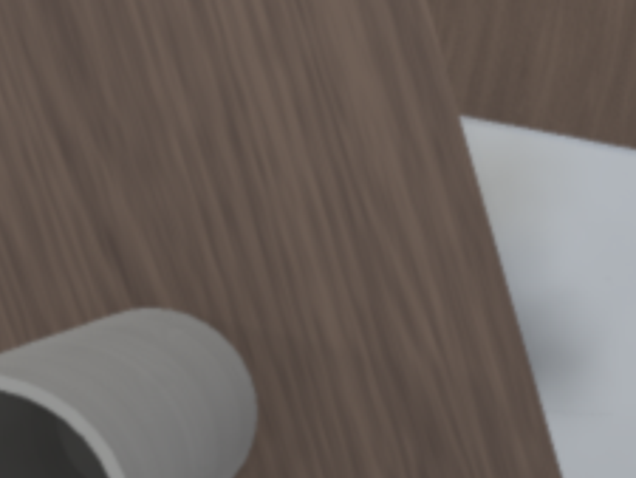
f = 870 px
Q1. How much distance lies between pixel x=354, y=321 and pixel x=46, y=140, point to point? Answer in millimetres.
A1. 111 mm

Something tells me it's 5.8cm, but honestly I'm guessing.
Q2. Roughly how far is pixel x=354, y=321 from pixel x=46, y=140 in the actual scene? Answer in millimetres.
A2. 111 mm

